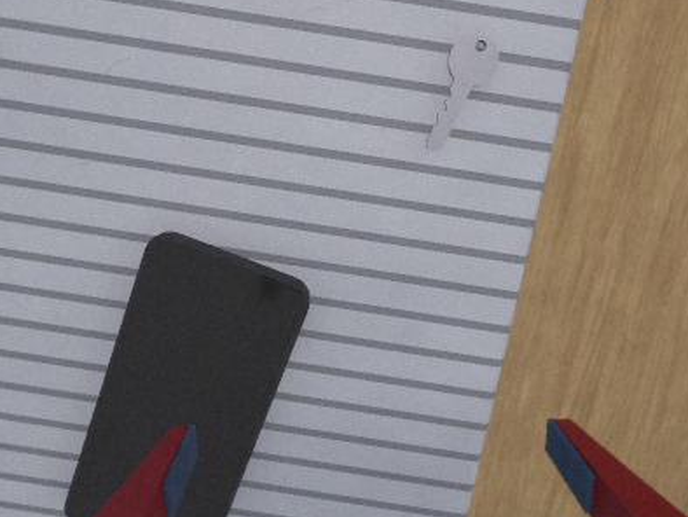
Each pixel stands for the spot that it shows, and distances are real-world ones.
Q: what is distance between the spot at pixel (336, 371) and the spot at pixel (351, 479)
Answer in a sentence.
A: The Euclidean distance from the spot at pixel (336, 371) to the spot at pixel (351, 479) measures 5.1cm.
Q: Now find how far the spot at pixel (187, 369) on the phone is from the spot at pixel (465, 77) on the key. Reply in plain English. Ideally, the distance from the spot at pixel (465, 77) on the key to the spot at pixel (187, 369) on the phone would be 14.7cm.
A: Straight-line distance, the spot at pixel (465, 77) on the key to the spot at pixel (187, 369) on the phone: 15.7cm.
